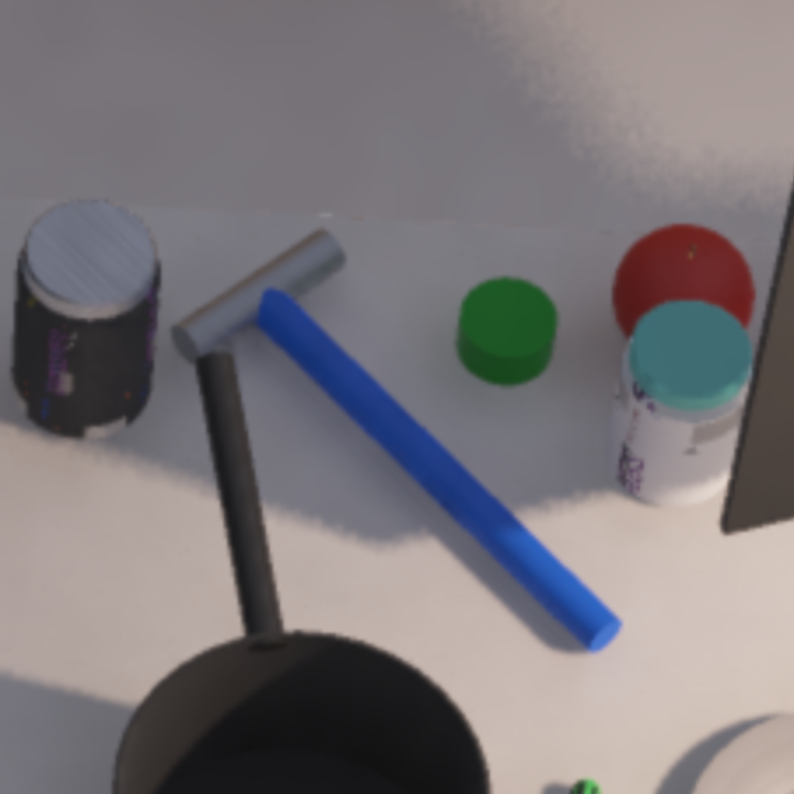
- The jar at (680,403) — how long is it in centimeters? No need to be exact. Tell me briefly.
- Somewhere around 12 centimeters.
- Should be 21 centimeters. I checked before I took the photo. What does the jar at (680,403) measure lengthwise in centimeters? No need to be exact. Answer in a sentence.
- It's 21 centimeters long.
